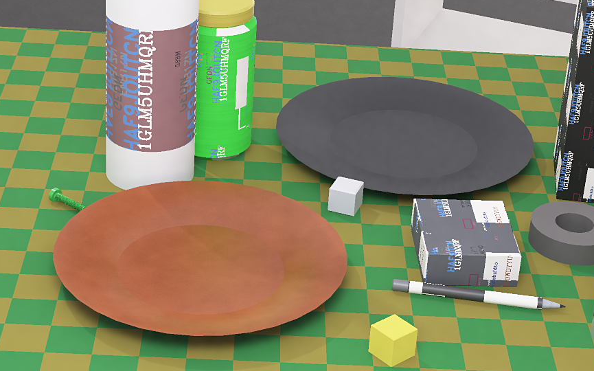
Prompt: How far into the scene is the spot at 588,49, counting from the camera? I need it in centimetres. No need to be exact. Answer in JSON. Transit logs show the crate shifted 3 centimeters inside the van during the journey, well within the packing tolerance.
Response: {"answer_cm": 122}

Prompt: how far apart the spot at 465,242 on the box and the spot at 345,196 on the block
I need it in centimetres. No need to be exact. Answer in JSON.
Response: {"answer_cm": 12}

